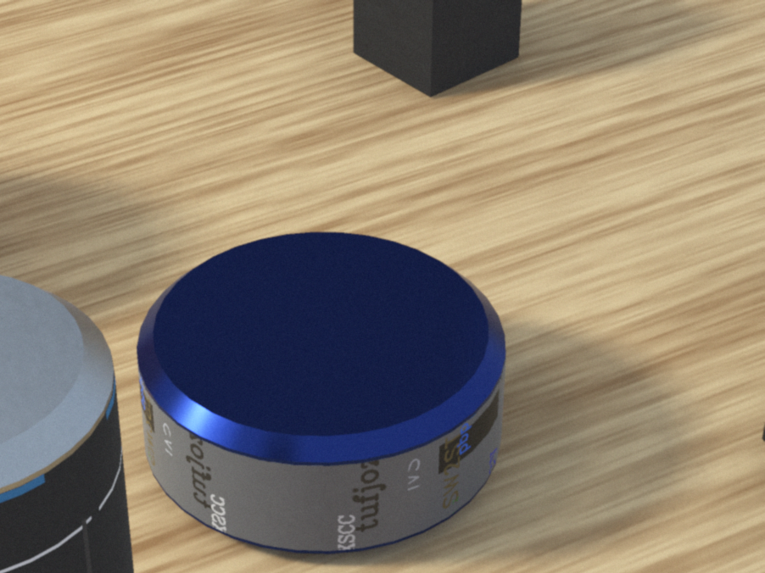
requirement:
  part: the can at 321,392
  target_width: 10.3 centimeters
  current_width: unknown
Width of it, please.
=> around 8.2 centimeters
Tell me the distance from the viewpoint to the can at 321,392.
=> around 42.9 centimeters
